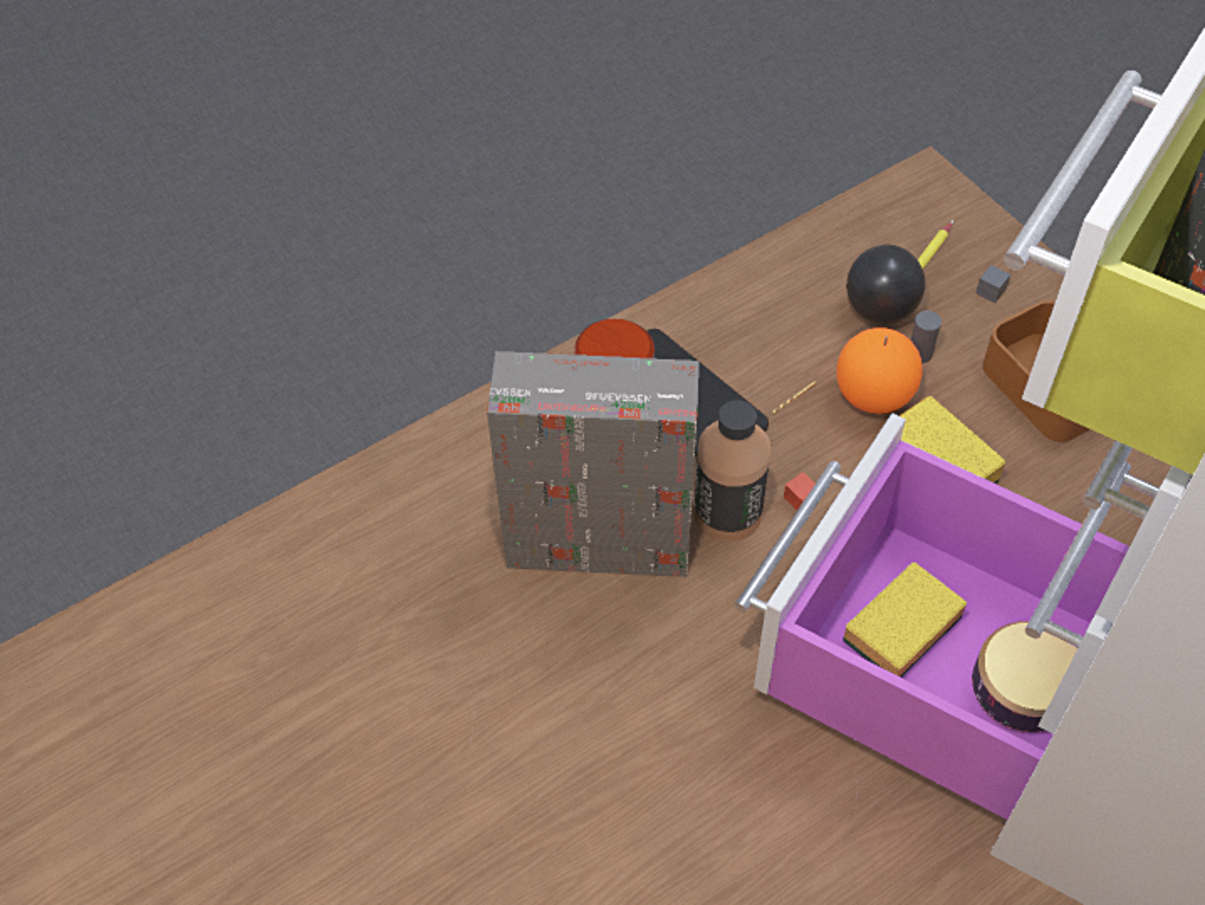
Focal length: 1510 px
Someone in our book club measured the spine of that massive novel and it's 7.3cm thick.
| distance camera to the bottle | 121.4cm |
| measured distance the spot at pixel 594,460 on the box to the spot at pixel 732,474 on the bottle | 12.9cm |
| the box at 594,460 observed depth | 114.2cm |
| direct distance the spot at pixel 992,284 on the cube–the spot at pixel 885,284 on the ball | 12.5cm |
